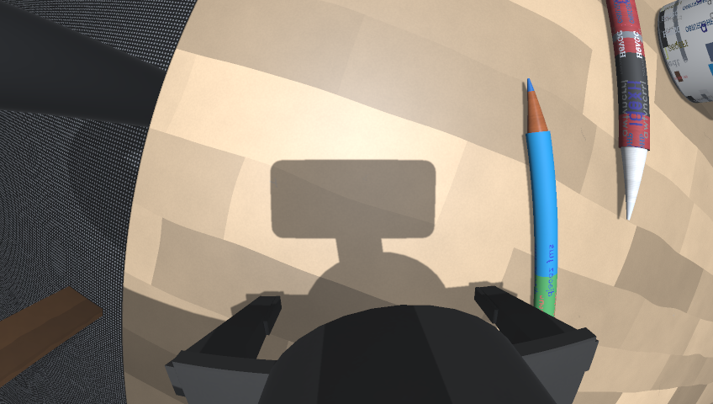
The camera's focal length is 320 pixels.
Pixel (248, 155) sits 115 mm from the camera.
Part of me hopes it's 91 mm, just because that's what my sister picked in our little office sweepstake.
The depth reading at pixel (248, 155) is 115 mm.
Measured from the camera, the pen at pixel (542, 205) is 110 mm away.
